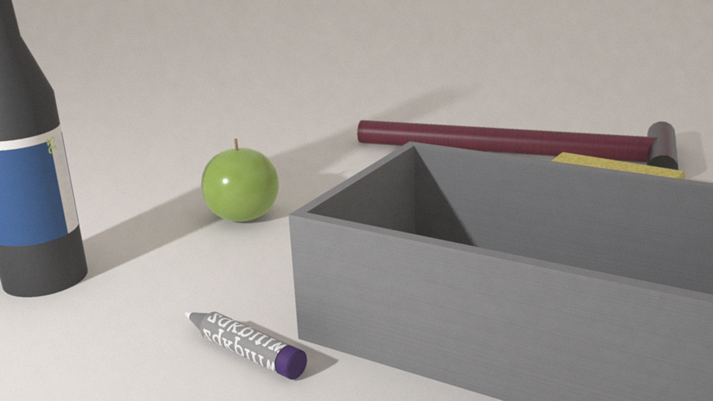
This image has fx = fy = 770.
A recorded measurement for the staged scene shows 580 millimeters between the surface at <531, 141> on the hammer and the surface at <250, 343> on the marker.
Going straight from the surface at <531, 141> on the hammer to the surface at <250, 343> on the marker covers 580 millimeters.
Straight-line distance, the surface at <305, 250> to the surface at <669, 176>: 475 millimeters.
